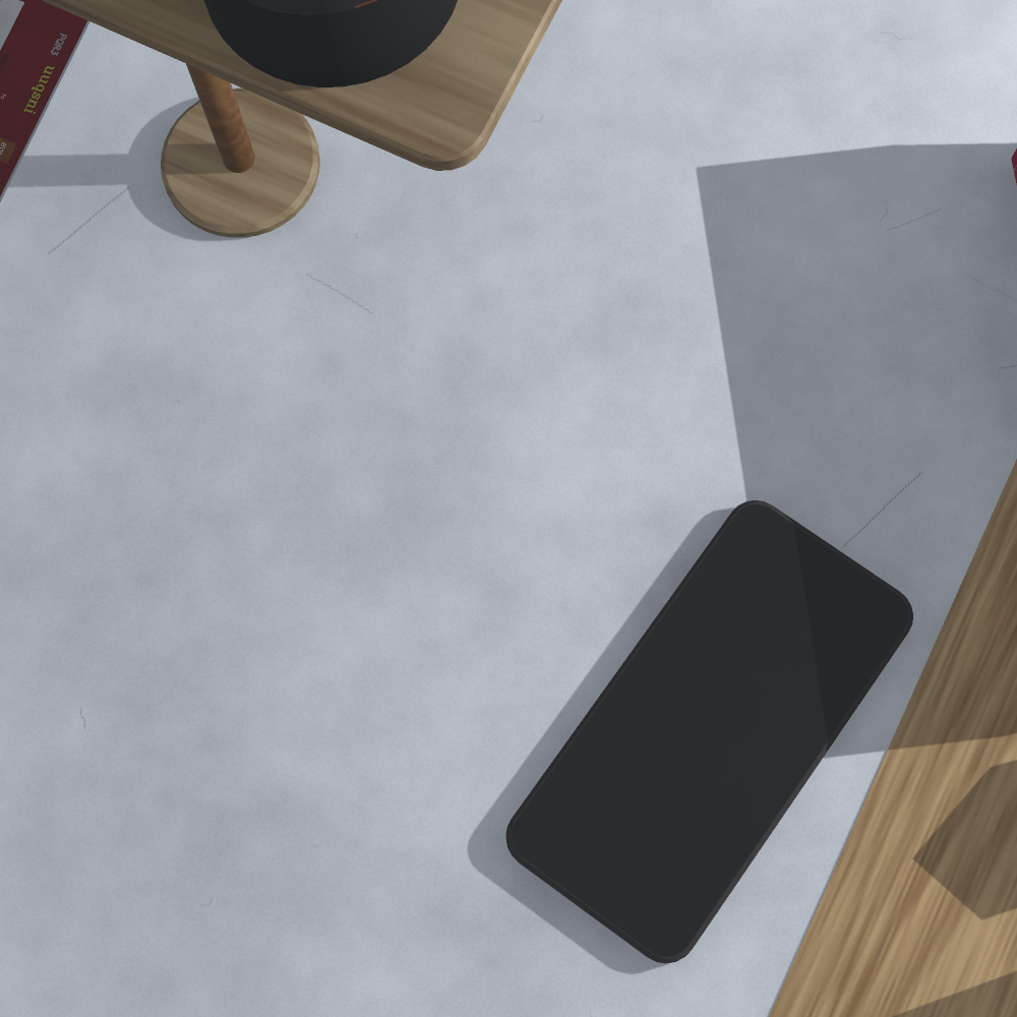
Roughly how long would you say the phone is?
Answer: Maybe 15.9 cm.
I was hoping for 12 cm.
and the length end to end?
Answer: Estimated 15.9 cm.
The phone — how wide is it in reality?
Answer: Around 7.6 cm across.
